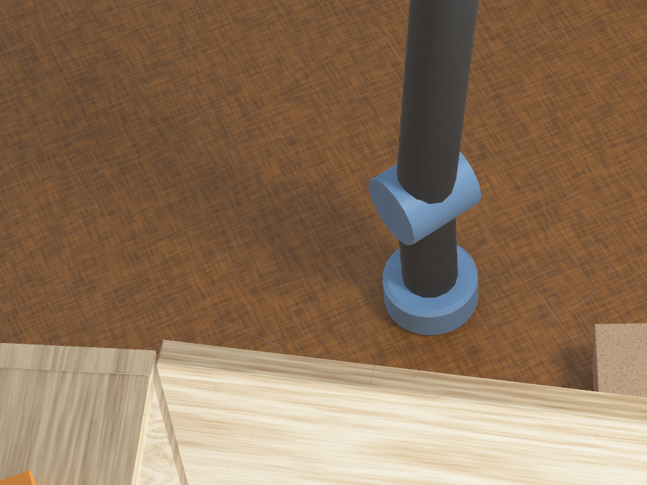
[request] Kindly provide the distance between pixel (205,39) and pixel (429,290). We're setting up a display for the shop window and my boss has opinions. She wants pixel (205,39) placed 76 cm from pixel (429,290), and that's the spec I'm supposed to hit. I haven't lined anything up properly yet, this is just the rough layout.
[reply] about 37.3 cm
